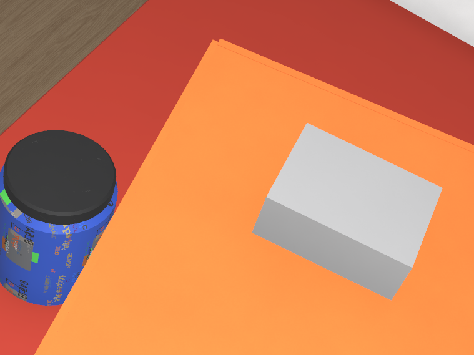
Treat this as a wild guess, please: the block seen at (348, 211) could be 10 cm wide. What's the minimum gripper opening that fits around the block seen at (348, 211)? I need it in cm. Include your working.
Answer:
Distance from the camera ≈ 48.5 cm
Opposite edges: (277, 177), (420, 245)
Apparent size = √((420 - 277)² + (245 - 177)²) = 158 px
Focal length ≈ 1000 px
Real size = distance from the camera · apparent size / focal length = 48.5 · 158 / 1000 = 7.7 cm
